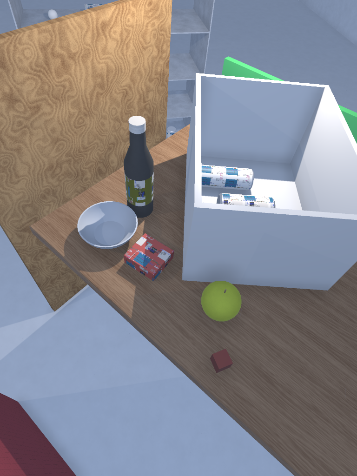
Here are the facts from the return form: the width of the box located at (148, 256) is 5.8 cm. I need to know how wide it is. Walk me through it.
Real size ≈ 5.8 cm, as given
Answer: 5.8 cm
